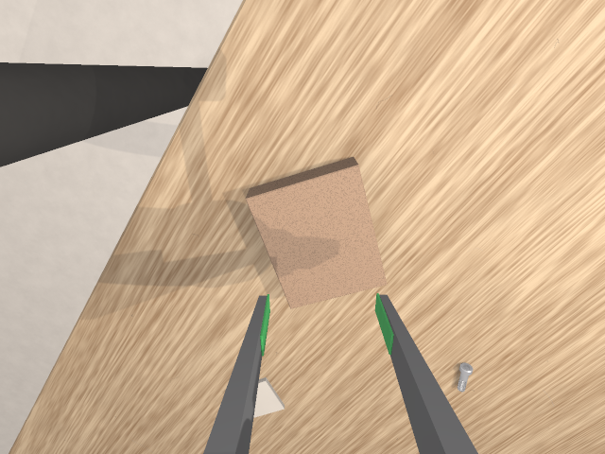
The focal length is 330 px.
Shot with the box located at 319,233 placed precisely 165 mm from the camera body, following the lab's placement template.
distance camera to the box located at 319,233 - 165 mm
